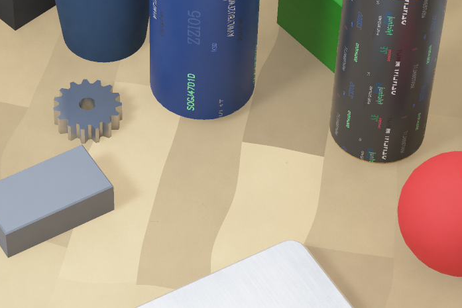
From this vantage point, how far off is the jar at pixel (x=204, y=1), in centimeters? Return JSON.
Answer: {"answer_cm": 86.7}
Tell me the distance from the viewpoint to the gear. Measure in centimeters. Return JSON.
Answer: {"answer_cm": 92.9}
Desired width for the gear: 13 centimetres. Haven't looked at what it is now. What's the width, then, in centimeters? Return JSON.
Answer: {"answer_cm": 3.9}
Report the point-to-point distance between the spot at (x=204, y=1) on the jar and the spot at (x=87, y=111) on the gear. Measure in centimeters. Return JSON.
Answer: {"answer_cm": 10.8}
